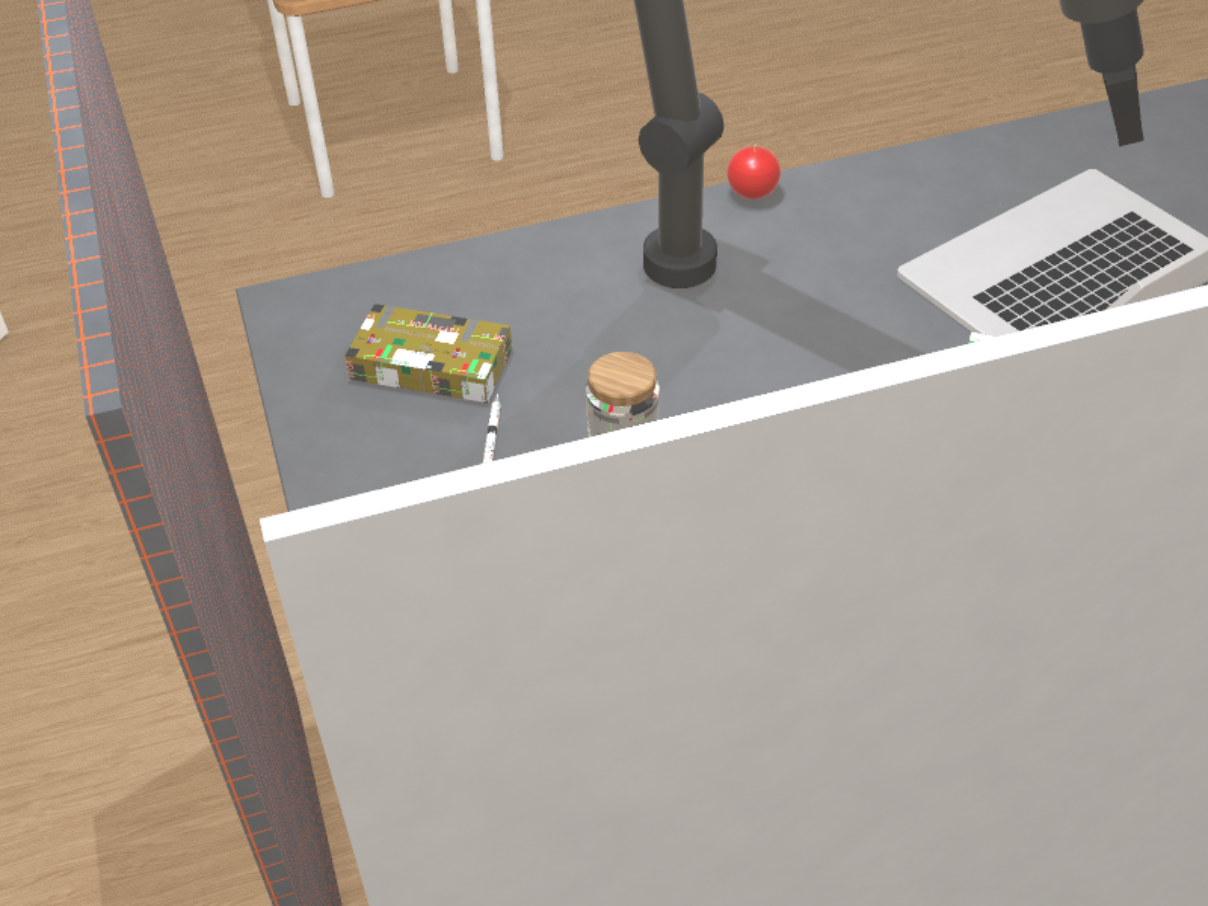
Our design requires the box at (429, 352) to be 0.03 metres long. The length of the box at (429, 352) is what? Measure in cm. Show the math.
Distance ≈ 164.0 cm
Edges: (353, 339), (505, 365)
Apparent span = √((505 - 353)² + (365 - 339)²) = 154 px
Focal length ≈ 1510 px
Actual span = distance · apparent span / focal length = 164.0 · 154 / 1510 = 16.7 cm
